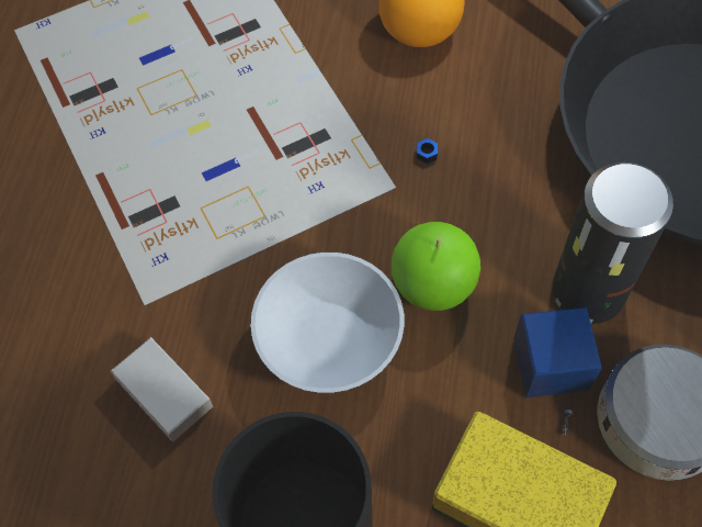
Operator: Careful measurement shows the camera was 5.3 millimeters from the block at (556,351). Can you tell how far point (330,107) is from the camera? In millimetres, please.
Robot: 782 millimeters.
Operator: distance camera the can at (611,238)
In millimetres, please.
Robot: 580 millimeters or so.
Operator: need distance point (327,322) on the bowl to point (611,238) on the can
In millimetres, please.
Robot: Approximately 213 millimeters.
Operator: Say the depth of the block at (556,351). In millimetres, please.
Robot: About 631 millimeters, going by the photo. Is 5.3 millimeters a typo?
